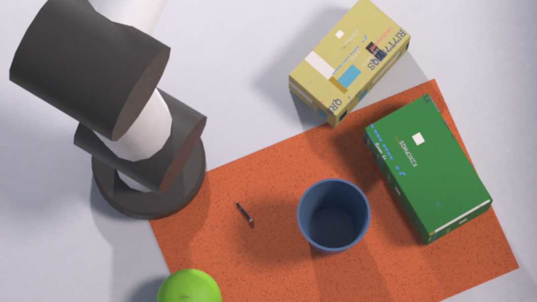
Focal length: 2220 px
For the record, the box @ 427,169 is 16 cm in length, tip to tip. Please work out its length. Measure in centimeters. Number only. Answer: 16
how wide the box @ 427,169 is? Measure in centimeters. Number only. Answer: 10
